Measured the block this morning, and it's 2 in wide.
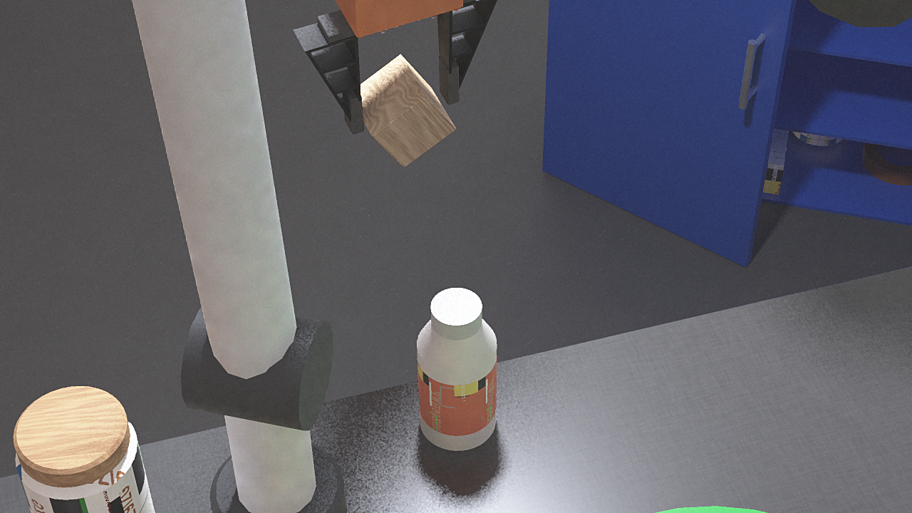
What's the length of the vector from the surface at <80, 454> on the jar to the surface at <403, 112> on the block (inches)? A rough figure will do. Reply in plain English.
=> In the real scene, the surface at <80, 454> on the jar and the surface at <403, 112> on the block are separated by 13 in, point to point.
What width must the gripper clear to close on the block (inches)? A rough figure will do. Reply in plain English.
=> For the block, the width is 2 in.
